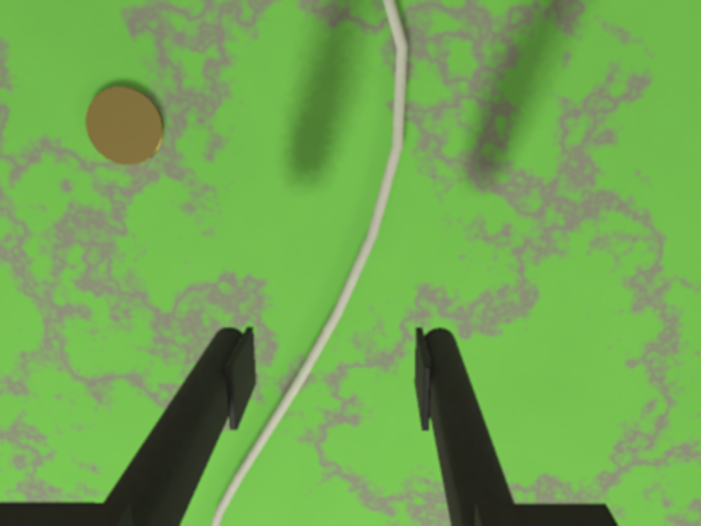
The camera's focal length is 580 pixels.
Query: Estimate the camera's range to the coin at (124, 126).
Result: 0.191 m or so.
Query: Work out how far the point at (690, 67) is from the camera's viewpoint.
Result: 0.182 m, roughly.
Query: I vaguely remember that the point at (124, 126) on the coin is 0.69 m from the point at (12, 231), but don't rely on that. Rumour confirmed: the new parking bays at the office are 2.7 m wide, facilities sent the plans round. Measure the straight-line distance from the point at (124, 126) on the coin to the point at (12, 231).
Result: Around 0.057 m.
